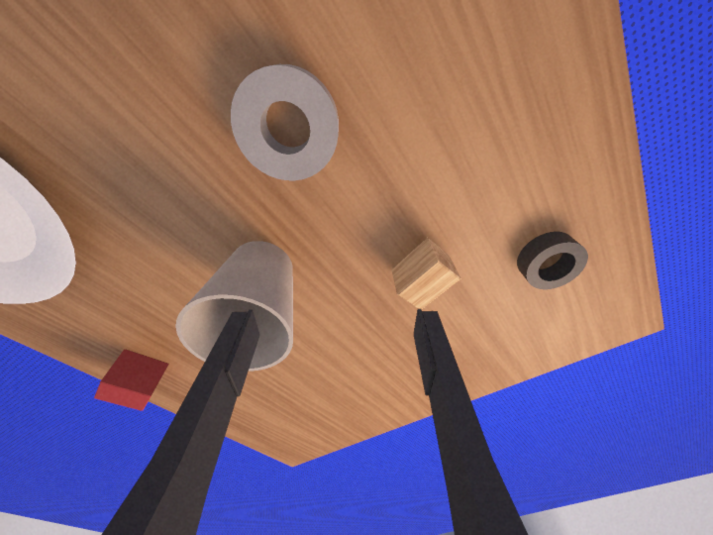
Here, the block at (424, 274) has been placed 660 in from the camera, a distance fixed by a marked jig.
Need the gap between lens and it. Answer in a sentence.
That 660 in doesn't fit this picture. I'd estimate 9.6 in.

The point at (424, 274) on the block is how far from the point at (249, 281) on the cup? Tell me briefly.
Estimated: 5.3 in.

